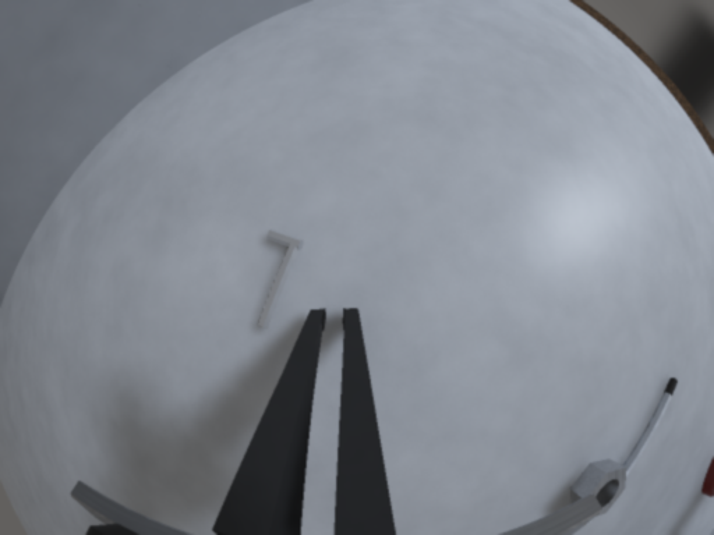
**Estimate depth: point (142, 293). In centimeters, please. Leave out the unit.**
16.4

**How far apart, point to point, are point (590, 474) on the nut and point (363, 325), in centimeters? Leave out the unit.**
19.1

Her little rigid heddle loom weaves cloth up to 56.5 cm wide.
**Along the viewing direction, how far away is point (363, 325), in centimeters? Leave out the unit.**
14.6

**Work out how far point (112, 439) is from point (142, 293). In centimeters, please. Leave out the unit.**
14.3

